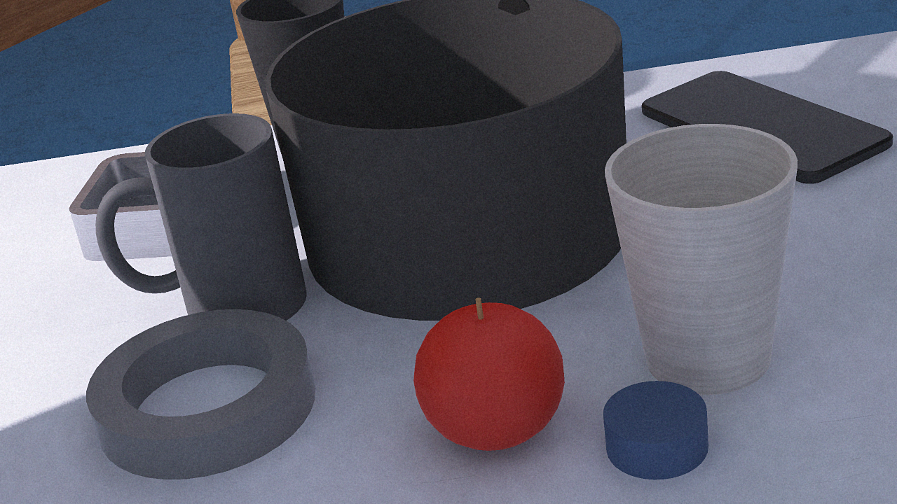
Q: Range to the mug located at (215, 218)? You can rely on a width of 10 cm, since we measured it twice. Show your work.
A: True size = 10.0 cm (your figure)
Edge pixels: (99, 249), (288, 209)
Size in pixels = √((288 - 99)² + (249 - 209)²) = 193 px
Focal length ≈ 1360 px
Distance = focal length × true size / size in pixels = 1360 × 10.0 / 193 = 70.5 cm
